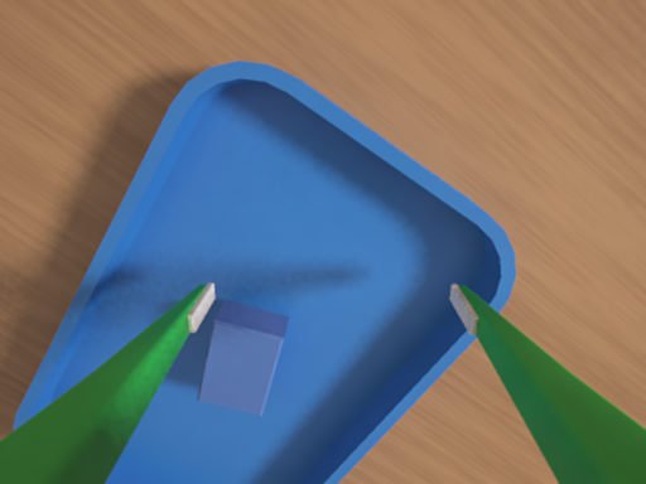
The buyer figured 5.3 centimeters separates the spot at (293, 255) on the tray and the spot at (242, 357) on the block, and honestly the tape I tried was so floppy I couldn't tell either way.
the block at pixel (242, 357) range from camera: 14.4 centimeters.
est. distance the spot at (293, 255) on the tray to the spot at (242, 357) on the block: 4 centimeters.
